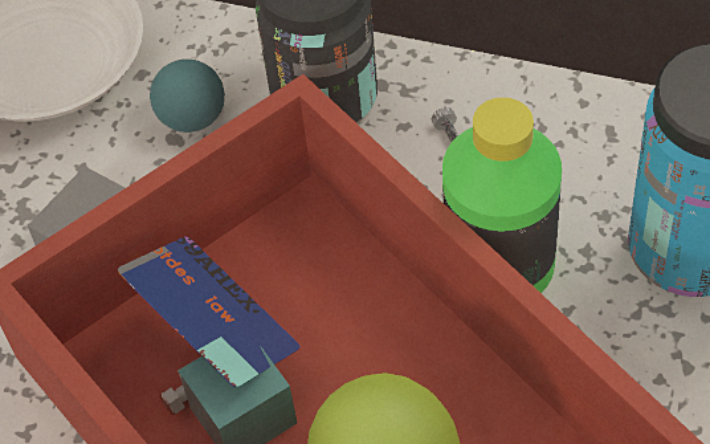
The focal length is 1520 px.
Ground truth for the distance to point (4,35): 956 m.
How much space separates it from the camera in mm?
Roughly 956 mm. The 956 m figure must have the wrong number or unit.
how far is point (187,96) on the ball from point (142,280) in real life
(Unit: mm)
147 mm
